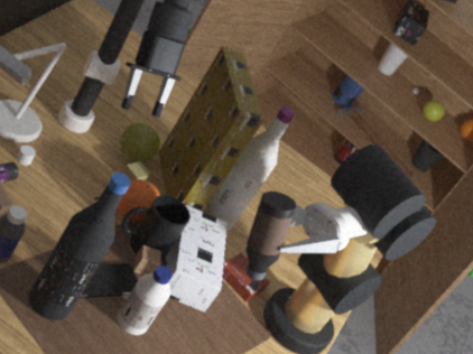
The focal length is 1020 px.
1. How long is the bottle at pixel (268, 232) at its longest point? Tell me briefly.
I make the bottle at pixel (268, 232) about 0.14 metres.
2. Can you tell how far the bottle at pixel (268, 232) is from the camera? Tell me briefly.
Close to 1.51 metres.
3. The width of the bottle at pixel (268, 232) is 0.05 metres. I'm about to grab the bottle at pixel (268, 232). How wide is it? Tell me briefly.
It's 0.05 metres.
